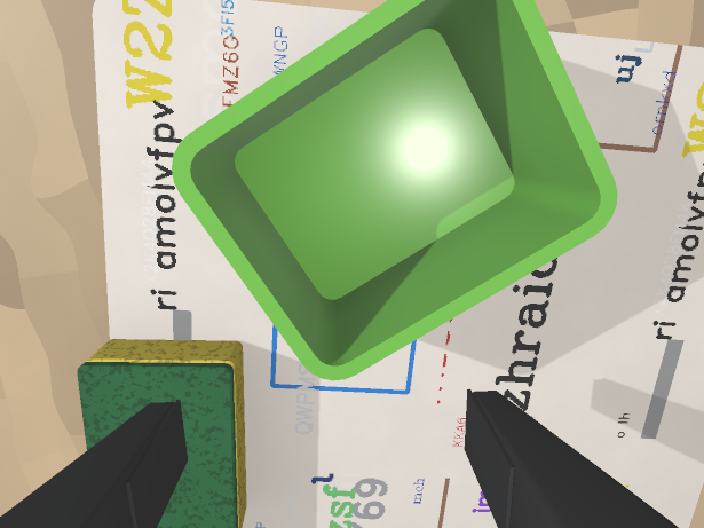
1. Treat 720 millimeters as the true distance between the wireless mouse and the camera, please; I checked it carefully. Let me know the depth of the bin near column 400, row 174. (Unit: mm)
233 millimeters
